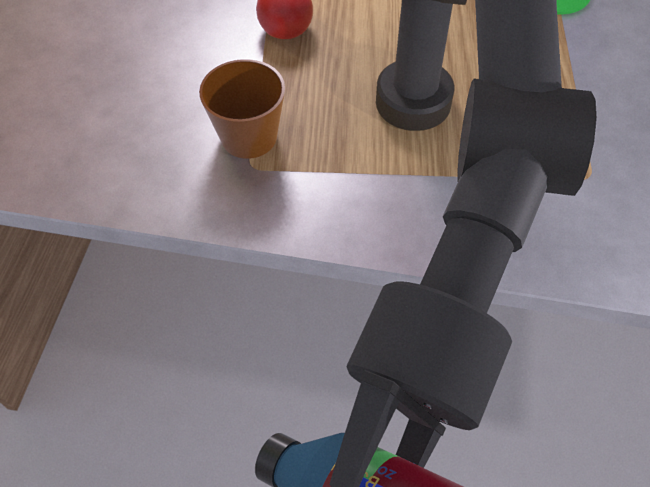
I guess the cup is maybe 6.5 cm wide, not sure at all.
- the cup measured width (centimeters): 8.6
